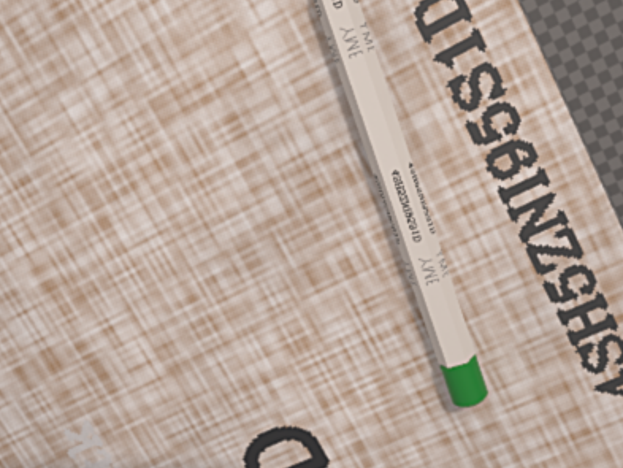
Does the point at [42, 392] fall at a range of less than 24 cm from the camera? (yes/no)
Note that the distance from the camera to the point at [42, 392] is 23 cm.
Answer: yes
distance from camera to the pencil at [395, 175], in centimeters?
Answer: 19
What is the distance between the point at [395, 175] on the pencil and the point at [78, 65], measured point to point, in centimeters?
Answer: 9
